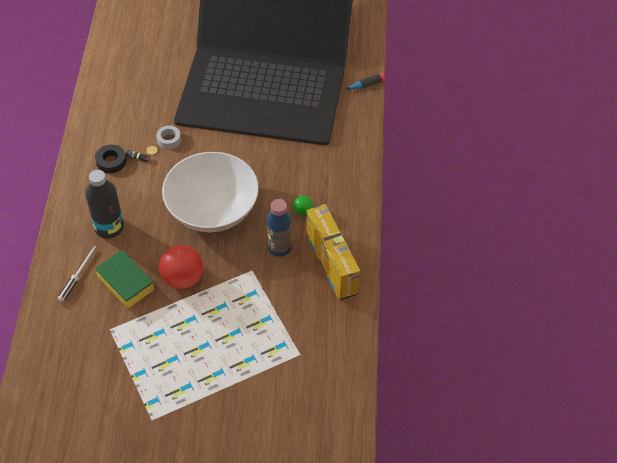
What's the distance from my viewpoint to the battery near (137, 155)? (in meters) 2.28
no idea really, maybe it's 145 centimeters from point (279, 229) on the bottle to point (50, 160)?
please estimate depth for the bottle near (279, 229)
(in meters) 2.07
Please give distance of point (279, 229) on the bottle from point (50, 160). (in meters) 1.37
